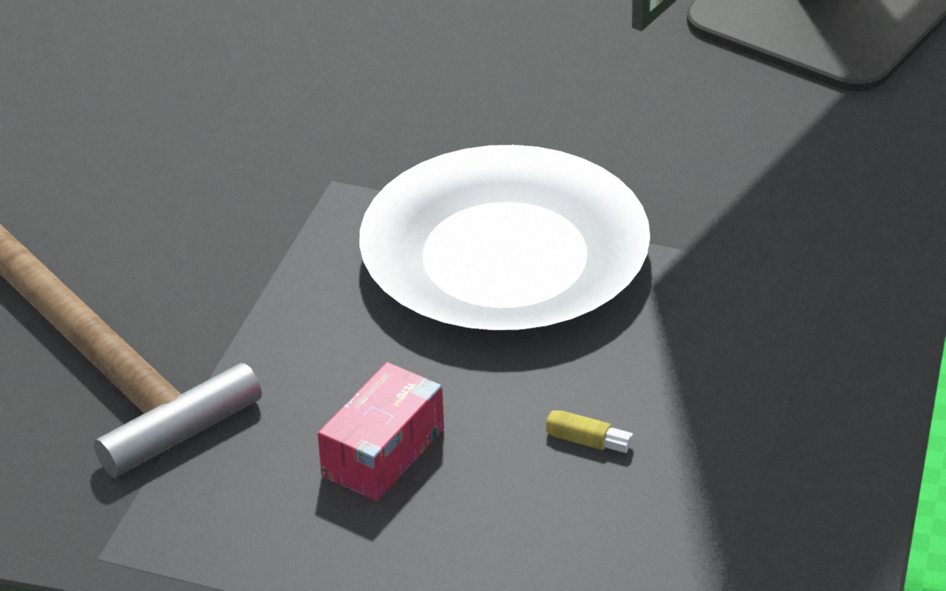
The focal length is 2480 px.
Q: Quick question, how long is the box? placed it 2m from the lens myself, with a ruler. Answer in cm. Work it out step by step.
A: Depth: about 200.0 cm, as given
Endpoints: (334, 481), (427, 380)
Size in the image = sqrt((427 - 334)^2 + (481 - 380)^2) = 137 px
Real size = depth * size in the image / focal length = 200.0 * 137 / 2480 = 11.0 cm
